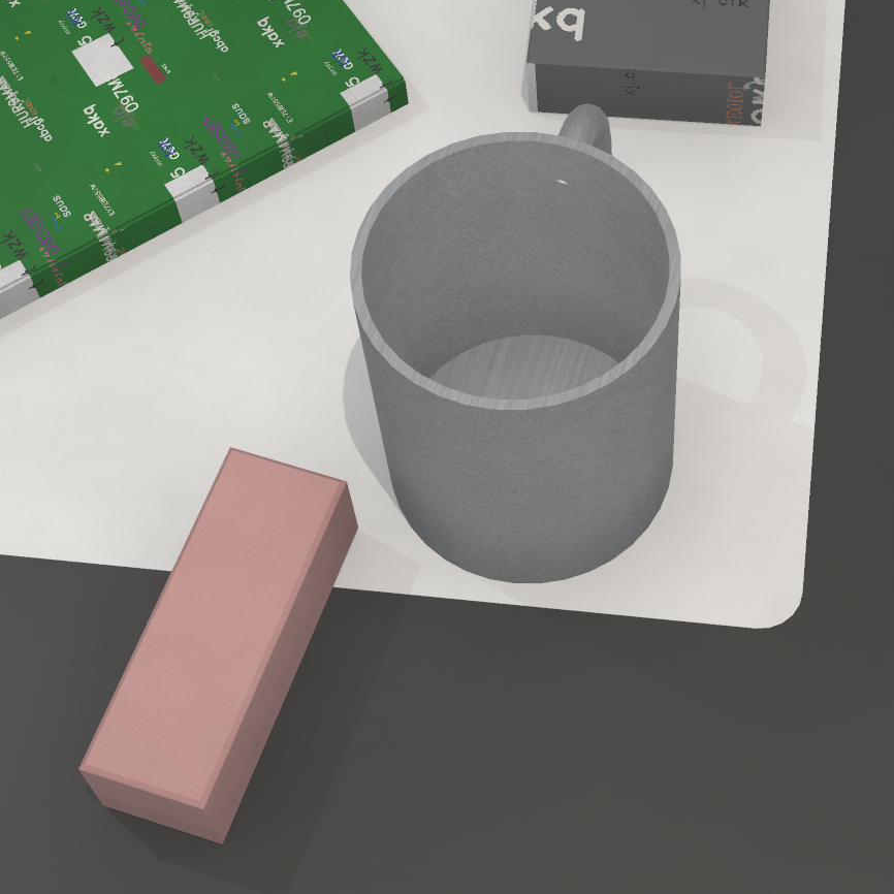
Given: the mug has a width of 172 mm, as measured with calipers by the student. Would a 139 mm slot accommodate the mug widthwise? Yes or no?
no
